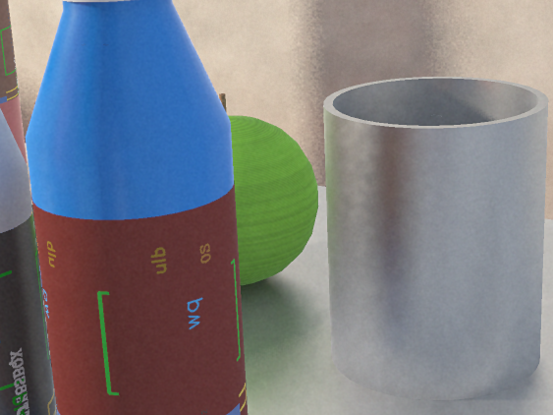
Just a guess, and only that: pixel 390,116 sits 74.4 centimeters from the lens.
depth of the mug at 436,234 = 34.9 centimeters
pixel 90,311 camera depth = 27.6 centimeters
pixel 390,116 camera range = 40.6 centimeters
